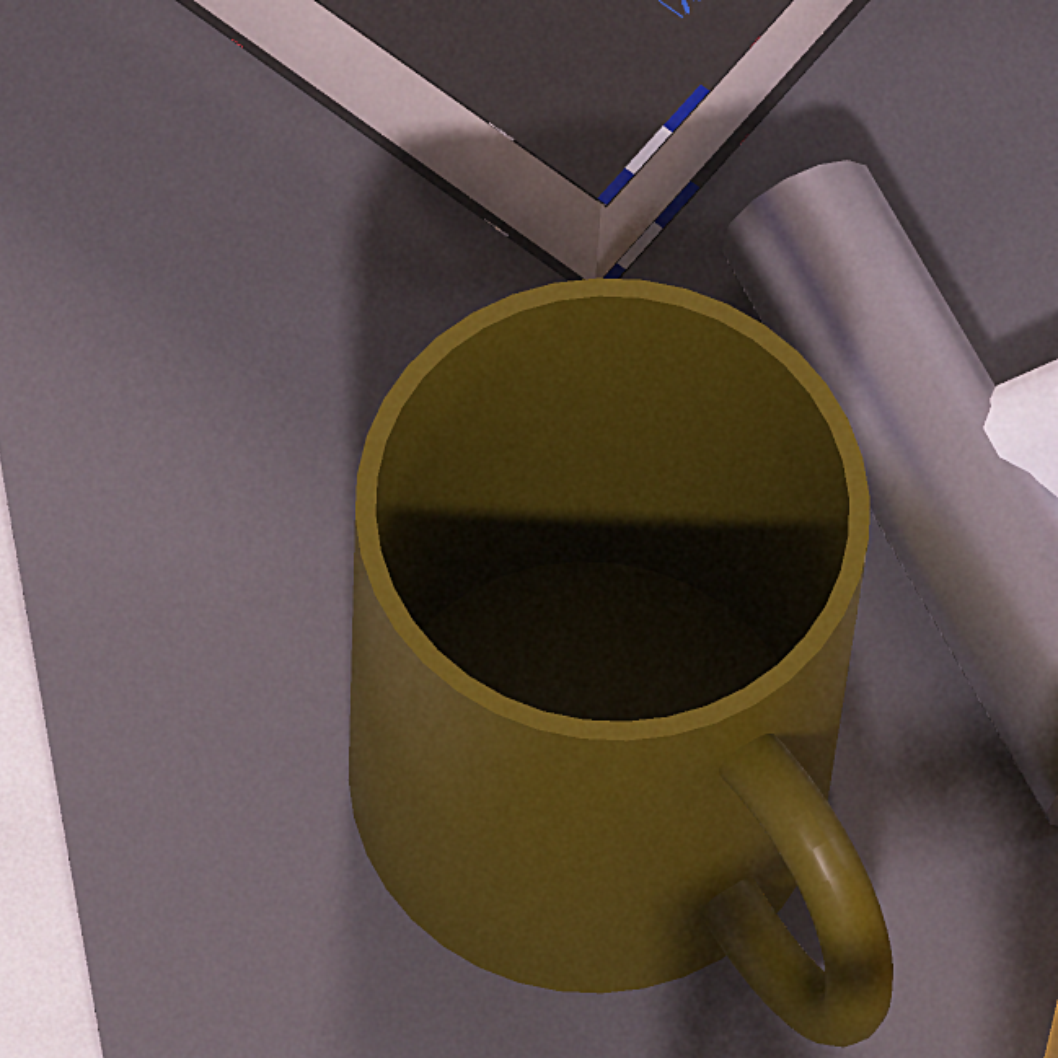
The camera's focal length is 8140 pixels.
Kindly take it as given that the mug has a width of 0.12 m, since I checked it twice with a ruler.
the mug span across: 0.12 m
